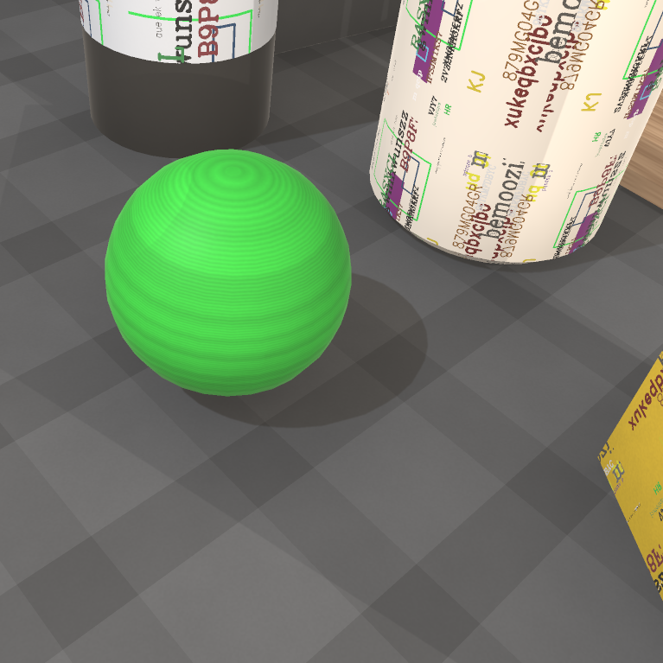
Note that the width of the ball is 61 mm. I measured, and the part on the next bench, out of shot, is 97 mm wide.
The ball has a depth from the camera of 180 mm.
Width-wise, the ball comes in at 61 mm.
